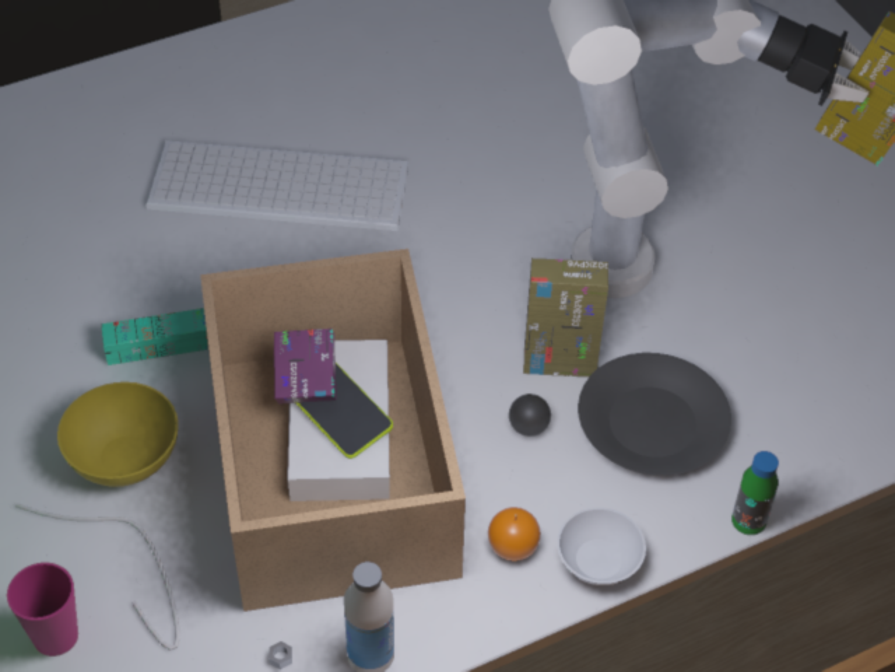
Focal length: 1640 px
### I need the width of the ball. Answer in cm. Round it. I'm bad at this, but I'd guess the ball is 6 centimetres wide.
5

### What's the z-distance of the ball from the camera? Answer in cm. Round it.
204

